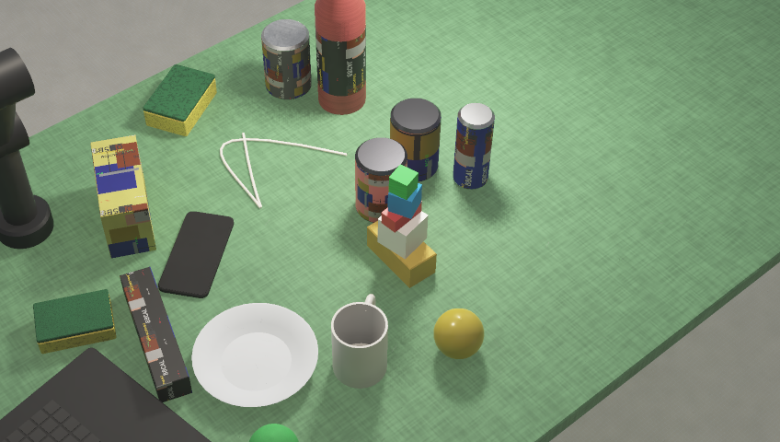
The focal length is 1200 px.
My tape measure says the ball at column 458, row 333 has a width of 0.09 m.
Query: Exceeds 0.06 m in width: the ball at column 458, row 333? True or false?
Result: True
